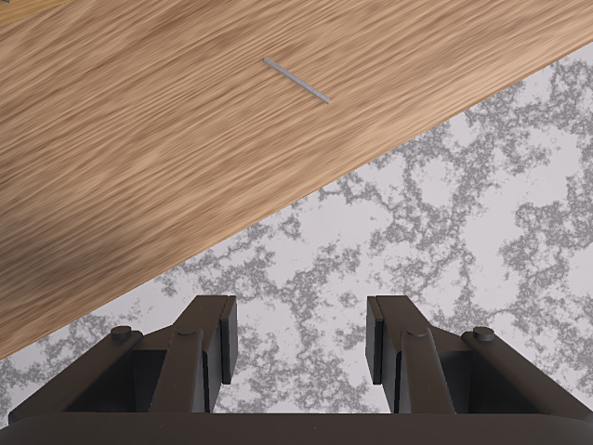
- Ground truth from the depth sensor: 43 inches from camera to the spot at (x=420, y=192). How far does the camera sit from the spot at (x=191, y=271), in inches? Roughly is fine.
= 44
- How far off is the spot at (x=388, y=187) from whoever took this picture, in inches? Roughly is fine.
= 43
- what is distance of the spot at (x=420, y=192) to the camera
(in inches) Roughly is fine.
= 43
